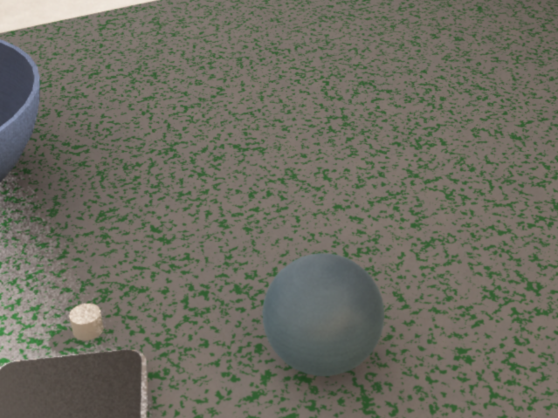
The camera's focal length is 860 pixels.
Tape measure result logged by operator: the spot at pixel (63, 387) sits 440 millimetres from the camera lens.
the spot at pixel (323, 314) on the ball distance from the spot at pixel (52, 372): 147 millimetres
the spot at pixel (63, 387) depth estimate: 440 millimetres
